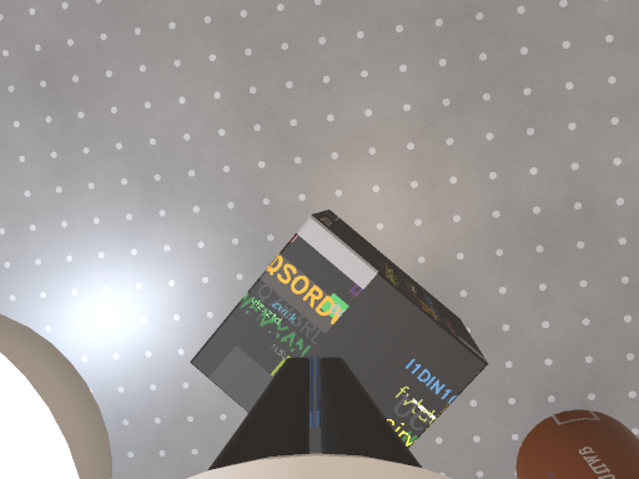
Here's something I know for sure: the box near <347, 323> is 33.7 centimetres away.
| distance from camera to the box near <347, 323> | 33.7 centimetres |
